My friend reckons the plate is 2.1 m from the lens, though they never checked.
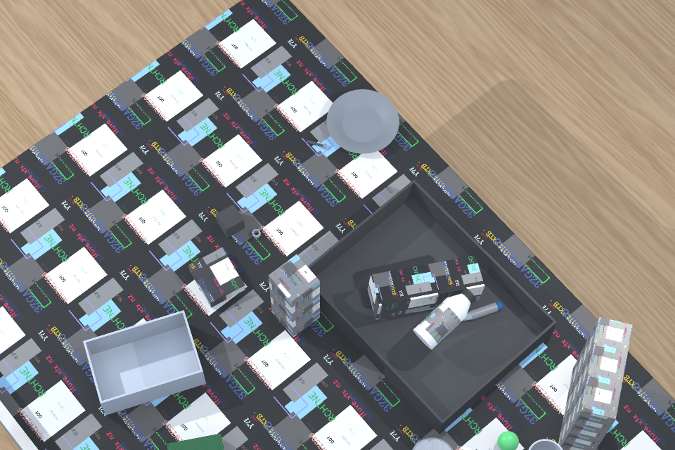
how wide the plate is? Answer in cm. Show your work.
Distance from the camera ≈ 298.2 cm
Edge pixels: (327, 121), (399, 121)
Size in the image = 399 - 327 = 72 px
Focal length ≈ 1440 px
True size = distance from the camera · size in the image / focal length = 298.2 · 72 / 1440 = 14.9 cm
